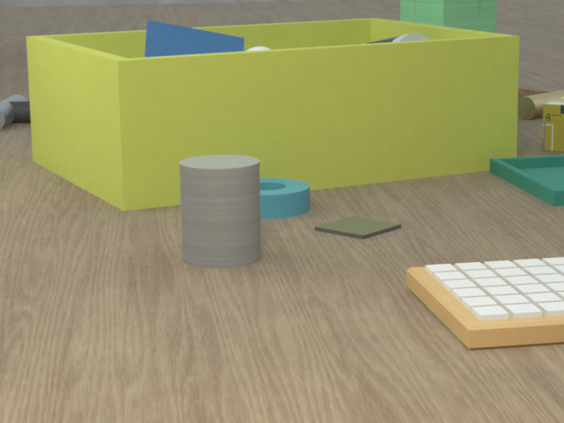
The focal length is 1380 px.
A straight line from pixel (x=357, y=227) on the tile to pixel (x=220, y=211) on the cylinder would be 14.5cm long.
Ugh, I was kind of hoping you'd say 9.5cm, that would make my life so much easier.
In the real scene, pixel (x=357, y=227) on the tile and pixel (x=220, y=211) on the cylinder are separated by 14.5cm, point to point.
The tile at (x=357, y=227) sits 101.8cm from the camera.
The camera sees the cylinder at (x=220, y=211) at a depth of 91.1cm.
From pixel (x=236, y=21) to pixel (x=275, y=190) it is 195.9cm.
